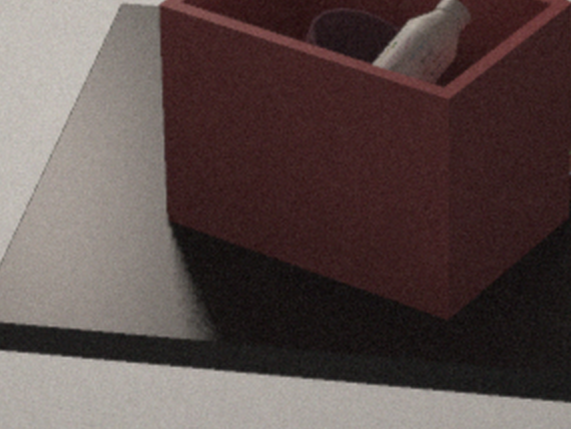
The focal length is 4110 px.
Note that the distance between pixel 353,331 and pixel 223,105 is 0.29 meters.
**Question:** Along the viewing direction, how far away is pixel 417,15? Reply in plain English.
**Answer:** The camera is separated from pixel 417,15 by 4.57 meters.

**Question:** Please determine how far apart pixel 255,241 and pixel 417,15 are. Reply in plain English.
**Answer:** Going straight from pixel 255,241 to pixel 417,15 covers 0.31 meters.

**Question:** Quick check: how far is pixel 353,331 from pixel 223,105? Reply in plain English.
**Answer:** Pixel 353,331 and pixel 223,105 are 0.29 meters apart.

